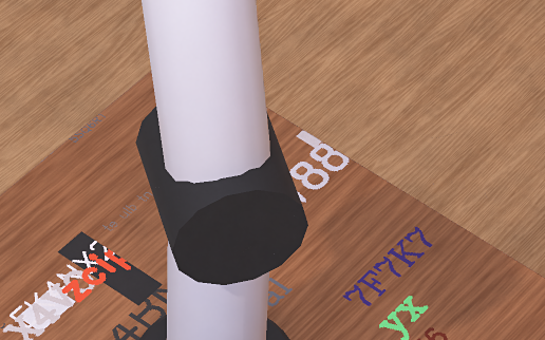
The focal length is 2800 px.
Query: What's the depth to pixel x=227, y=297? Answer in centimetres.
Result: Its depth is about 150 centimetres.
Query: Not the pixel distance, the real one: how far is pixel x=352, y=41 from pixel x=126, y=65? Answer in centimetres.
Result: About 22 centimetres, straight-line.
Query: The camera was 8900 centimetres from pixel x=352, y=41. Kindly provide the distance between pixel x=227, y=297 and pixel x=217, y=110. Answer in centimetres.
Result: The distance is about 15 centimetres.
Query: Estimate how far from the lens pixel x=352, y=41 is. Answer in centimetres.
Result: Roughly 273 centimetres. The 8900 centimetres figure must have the wrong number or unit.
